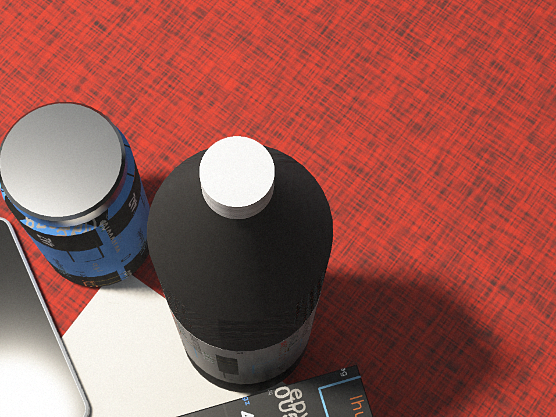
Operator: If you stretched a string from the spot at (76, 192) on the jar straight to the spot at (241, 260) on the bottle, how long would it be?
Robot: Somewhere around 16.9 centimetres.
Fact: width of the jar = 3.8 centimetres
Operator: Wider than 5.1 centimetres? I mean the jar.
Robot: No.
